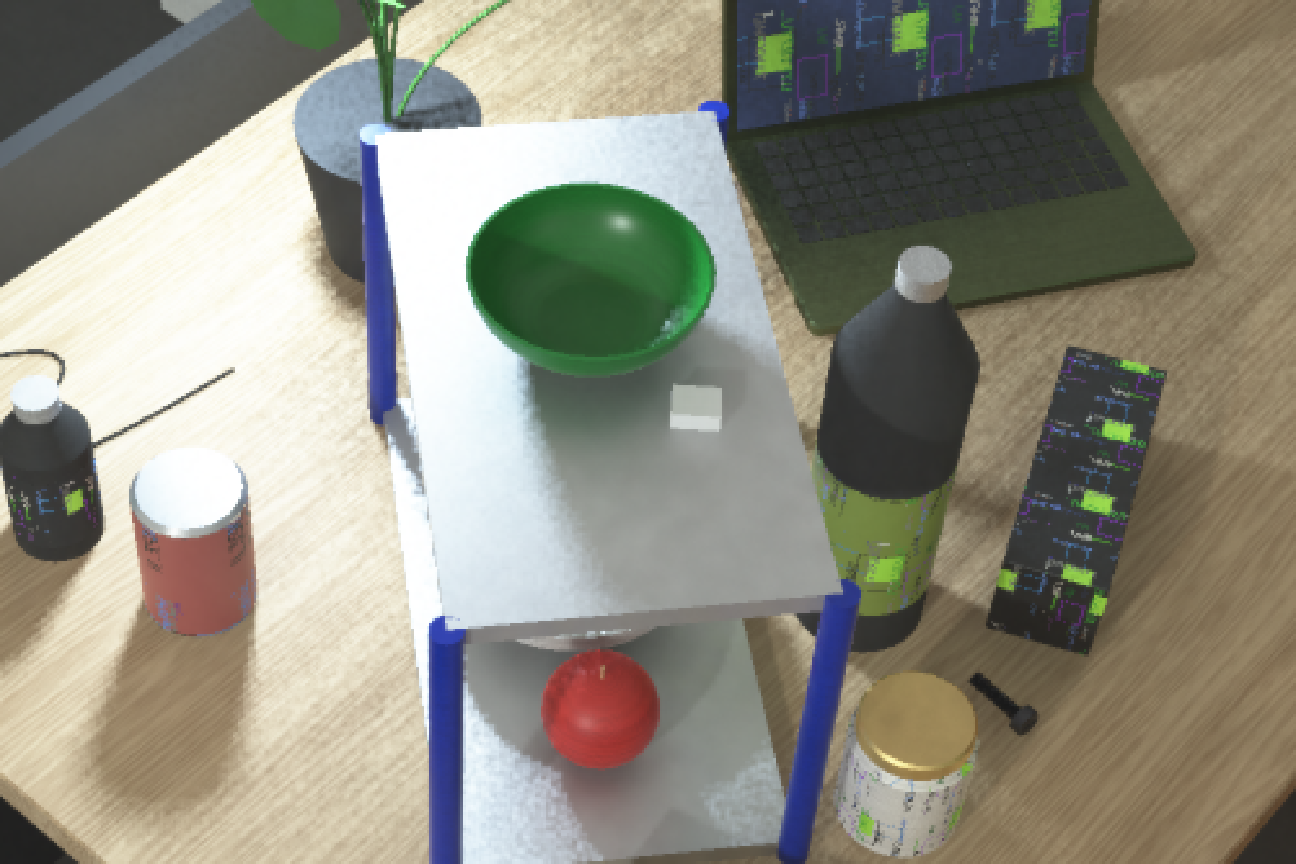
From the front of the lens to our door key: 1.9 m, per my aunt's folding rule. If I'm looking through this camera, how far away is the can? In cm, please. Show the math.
Physical size ≈ 7.1 cm
Edge pixels: (139, 547), (252, 536)
Size in the image = √((252 − 139)² + (547 − 536)²) = 114 px
Focal length ≈ 2560 px
Distance = focal length × physical size / size in the image = 2560 × 7.1 / 114 = 159.4 cm
